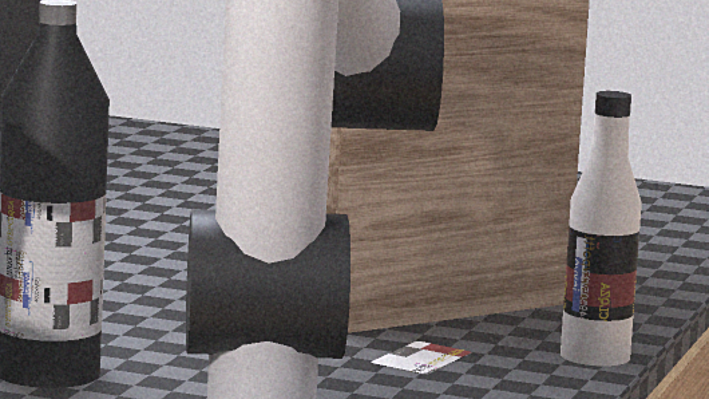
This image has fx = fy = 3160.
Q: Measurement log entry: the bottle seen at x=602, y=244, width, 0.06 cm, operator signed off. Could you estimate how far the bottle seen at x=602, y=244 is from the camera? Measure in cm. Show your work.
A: 0.06 cm can't be right, so I'll go by the picture.
Real size: about 5.9 cm
Edges: (569, 225), (638, 230)
Apparent size = sqrt((638 - 569)^2 + (230 - 225)^2) = 69 px
Depth = focal length * real size / apparent size = 3160 * 5.9 / 69 = 270.2 cm
